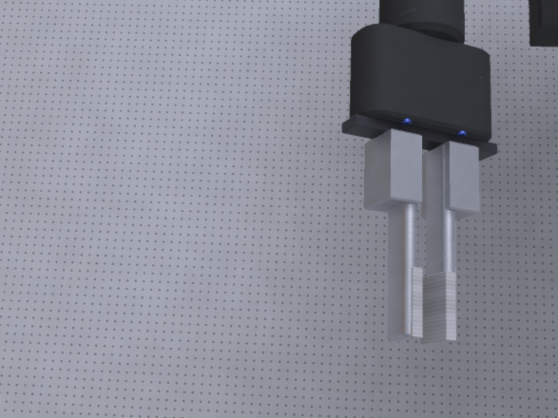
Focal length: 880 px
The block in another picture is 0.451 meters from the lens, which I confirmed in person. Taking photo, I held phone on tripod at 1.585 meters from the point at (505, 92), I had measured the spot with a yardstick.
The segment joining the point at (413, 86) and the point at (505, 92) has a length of 1.059 meters.
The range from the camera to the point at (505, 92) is 1.585 meters.
